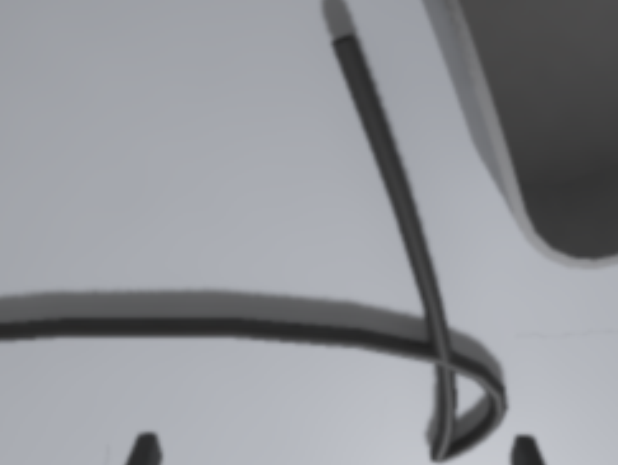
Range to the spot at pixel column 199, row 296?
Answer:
about 0.19 m
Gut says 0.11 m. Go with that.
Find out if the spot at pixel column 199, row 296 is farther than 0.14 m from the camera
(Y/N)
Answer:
Y
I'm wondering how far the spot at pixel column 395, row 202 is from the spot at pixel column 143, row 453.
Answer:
about 0.09 m
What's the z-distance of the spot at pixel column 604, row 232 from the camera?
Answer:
about 0.14 m
